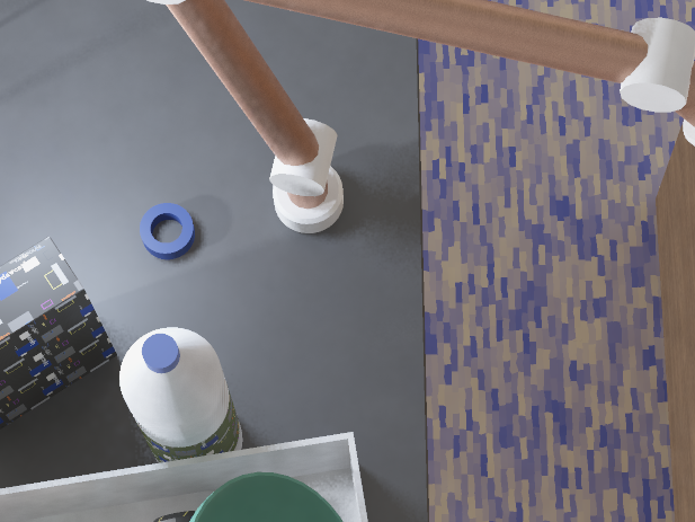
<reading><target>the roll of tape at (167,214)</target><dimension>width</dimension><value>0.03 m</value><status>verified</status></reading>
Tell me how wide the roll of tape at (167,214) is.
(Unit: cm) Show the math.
Actual span = 3.0 cm (as stated)
No estimate is needed, so the answer is 3.0 cm.
